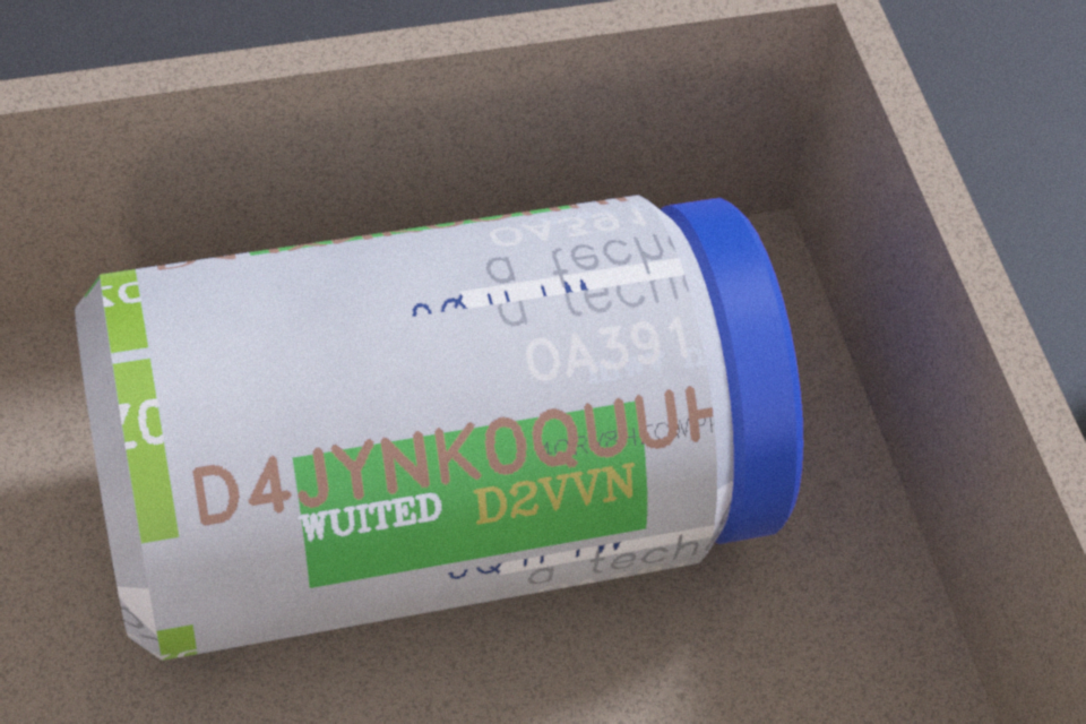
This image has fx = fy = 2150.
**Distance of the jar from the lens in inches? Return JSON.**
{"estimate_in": 16.4}

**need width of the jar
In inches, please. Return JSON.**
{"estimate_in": 3.1}

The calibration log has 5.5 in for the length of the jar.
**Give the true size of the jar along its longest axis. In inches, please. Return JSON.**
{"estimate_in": 5.5}

